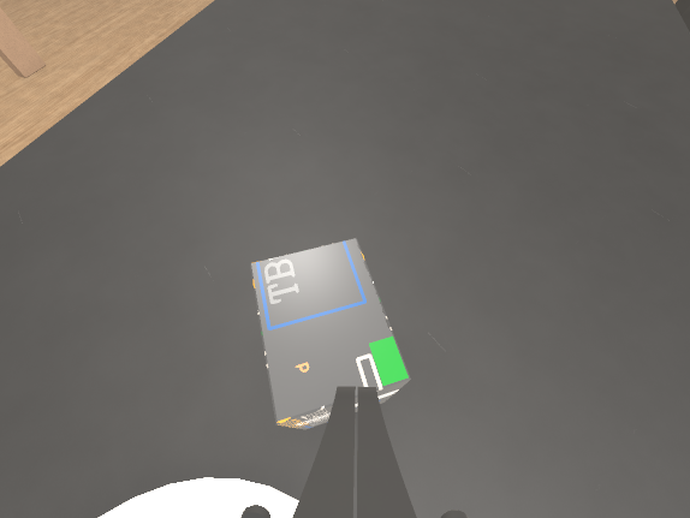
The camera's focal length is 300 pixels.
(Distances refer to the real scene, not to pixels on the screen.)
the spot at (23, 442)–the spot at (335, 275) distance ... 222 mm
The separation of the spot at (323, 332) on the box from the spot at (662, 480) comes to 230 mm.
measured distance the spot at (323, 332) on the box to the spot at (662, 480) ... 230 mm
